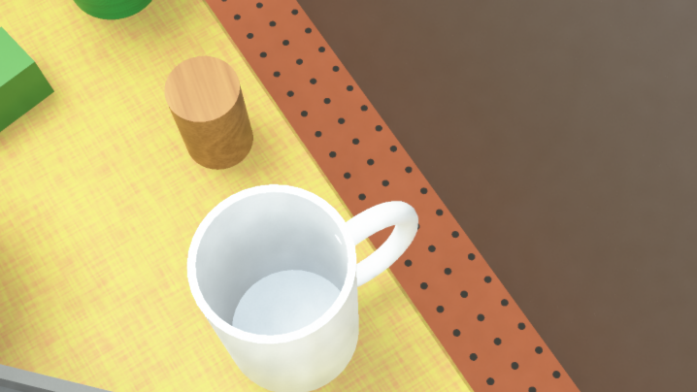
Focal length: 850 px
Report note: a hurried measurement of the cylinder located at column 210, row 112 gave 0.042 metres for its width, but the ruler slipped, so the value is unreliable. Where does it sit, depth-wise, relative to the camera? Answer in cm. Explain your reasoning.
True span ≈ 3.4 cm
Opposite edges: (175, 122), (244, 103)
Span in the image = √((244 − 175)² + (122 − 103)²) = 72 px
Depth = focal length × true span ÷ span in the image = 850 × 3.4 ÷ 72 = 40.1 cm
